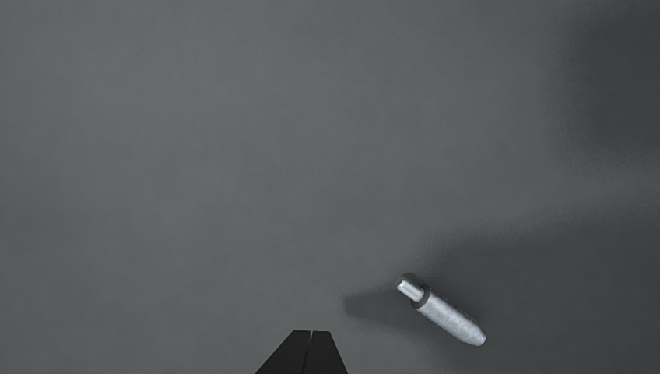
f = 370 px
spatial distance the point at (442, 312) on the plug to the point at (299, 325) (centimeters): 5.7
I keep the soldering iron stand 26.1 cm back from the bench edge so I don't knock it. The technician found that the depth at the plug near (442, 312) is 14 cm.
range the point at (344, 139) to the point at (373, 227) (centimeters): 3.5
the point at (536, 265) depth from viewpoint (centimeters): 14.3
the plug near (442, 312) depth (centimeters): 14
